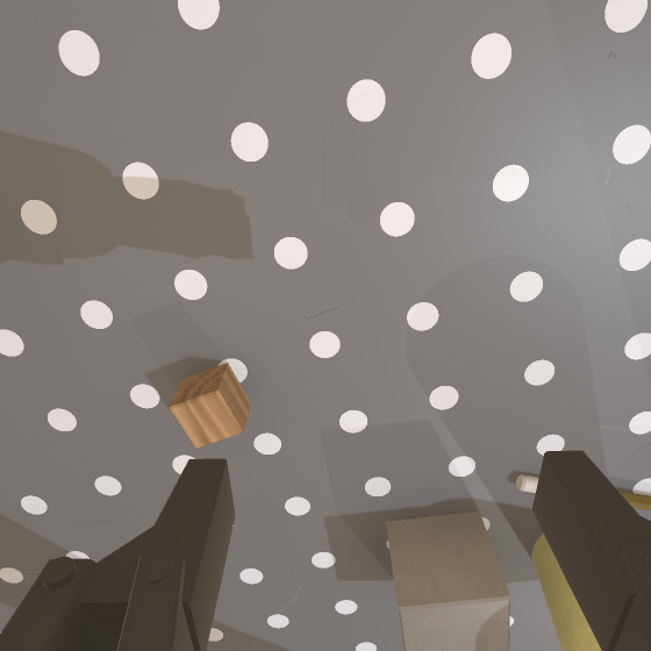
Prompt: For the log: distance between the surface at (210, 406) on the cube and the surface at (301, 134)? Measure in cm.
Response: approximately 11.5 centimetres

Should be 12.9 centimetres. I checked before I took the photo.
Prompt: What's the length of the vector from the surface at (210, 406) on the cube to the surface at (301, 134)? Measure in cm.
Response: 12.9 centimetres

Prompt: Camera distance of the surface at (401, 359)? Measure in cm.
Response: approximately 24.9 centimetres

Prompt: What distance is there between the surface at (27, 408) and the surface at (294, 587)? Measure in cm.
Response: approximately 20.5 centimetres

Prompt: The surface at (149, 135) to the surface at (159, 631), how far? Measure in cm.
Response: approximately 18.6 centimetres

